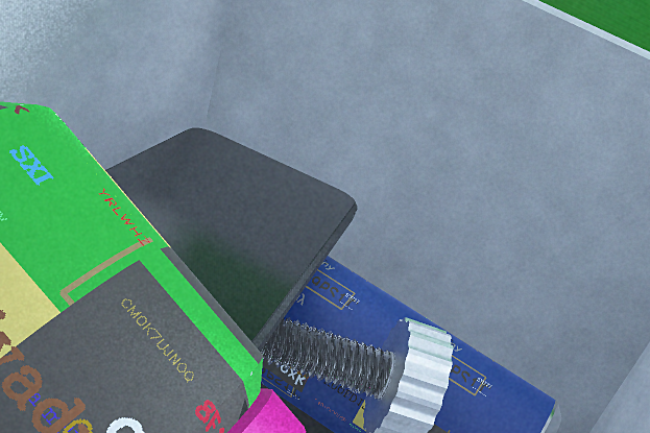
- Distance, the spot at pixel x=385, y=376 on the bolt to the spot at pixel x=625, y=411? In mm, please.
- about 172 millimetres
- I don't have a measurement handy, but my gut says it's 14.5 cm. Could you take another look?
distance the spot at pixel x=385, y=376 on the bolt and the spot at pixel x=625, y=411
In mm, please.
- about 172 millimetres
